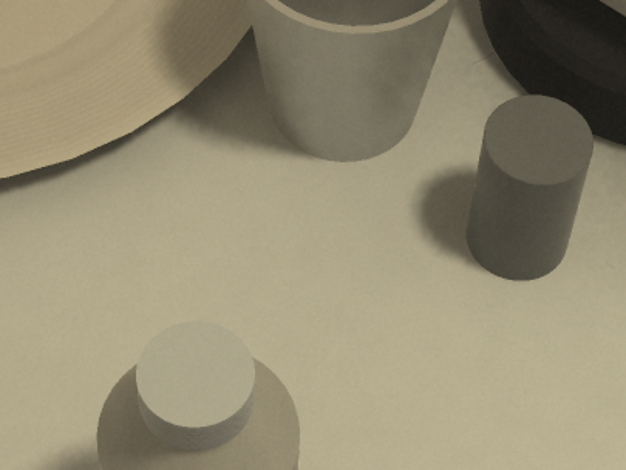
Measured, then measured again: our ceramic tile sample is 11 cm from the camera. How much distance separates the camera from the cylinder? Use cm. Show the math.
True size ≈ 3.3 cm
Edges: (477, 178), (580, 197)
Size in the image = sqrt((580 - 477)^2 + (197 - 178)^2) = 105 px
Focal length ≈ 1840 px
Depth = focal length * true size / size in the image = 1840 * 3.3 / 105 = 57.8 cm
